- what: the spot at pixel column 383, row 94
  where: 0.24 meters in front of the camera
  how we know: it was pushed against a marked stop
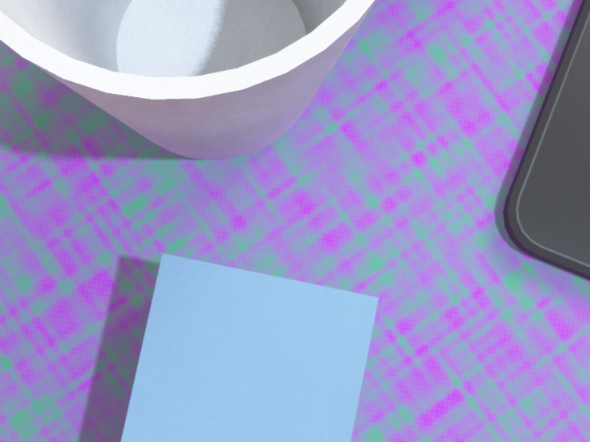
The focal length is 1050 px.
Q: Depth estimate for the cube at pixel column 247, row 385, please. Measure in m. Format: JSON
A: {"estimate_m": 0.191}
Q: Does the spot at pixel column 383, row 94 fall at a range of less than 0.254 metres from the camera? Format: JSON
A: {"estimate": true}
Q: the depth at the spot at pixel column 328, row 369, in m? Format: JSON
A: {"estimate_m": 0.191}
